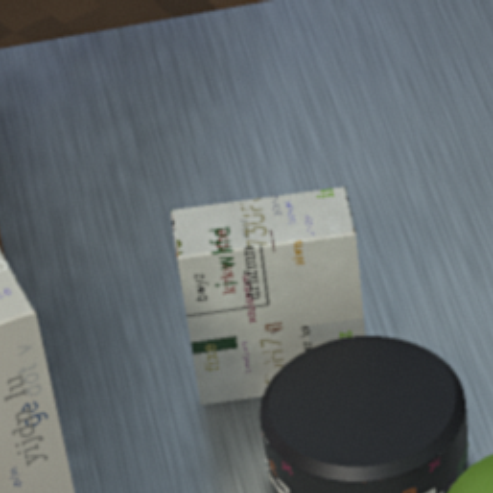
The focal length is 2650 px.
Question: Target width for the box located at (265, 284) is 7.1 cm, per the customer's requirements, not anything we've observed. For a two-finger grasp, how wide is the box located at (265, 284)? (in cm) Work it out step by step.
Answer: Distance from the camera: about 110.2 cm
Edge pixels: (186, 307), (359, 283)
Size in pixels = sqrt((359 - 186)^2 + (307 - 283)^2) = 175 px
Actual size = distance from the camera * size in pixels / focal length = 110.2 * 175 / 2650 = 7.3 cm
